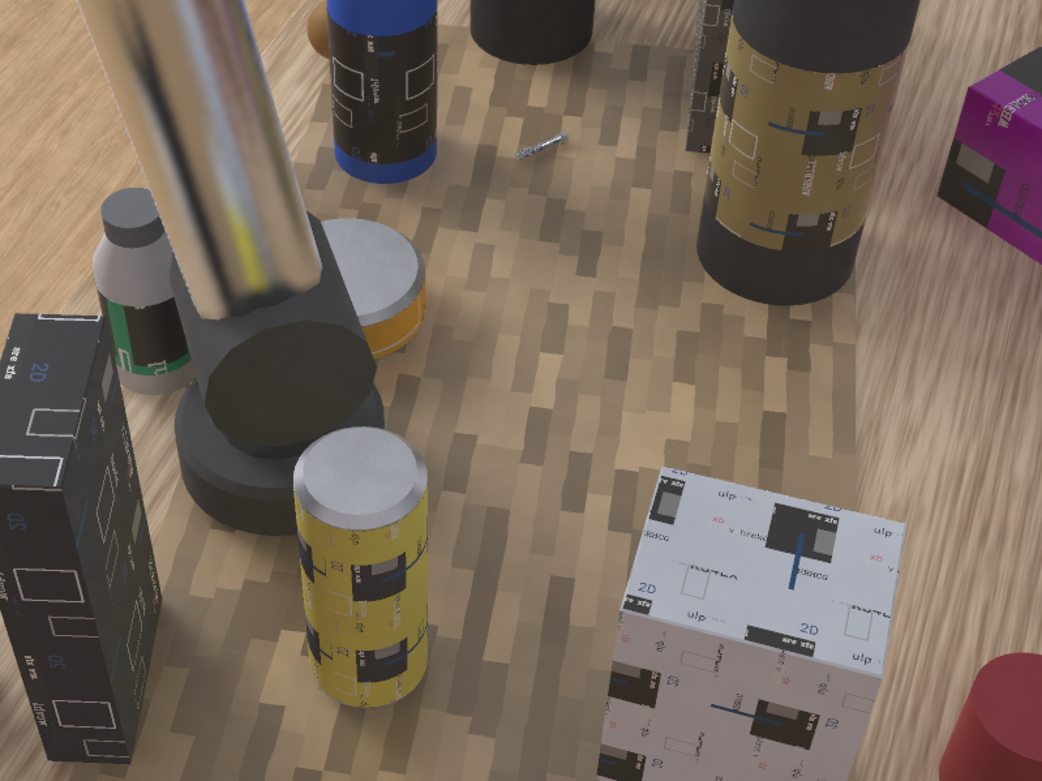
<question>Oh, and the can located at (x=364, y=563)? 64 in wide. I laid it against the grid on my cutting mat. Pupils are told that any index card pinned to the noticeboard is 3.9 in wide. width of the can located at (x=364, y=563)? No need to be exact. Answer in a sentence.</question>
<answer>That 64 in doesn't fit this picture. I'd estimate 2 in.</answer>
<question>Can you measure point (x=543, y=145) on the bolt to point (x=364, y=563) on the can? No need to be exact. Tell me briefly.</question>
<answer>Approximately 16 in.</answer>
